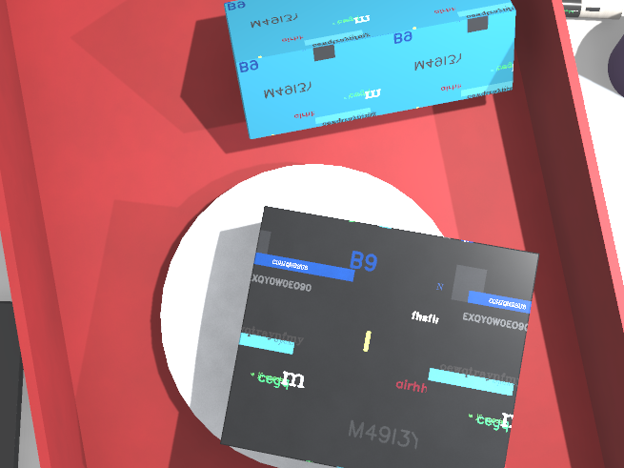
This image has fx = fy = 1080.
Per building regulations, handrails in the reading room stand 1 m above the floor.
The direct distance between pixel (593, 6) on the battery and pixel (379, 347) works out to 0.326 m.
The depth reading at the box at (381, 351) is 0.729 m.
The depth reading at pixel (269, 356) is 0.734 m.
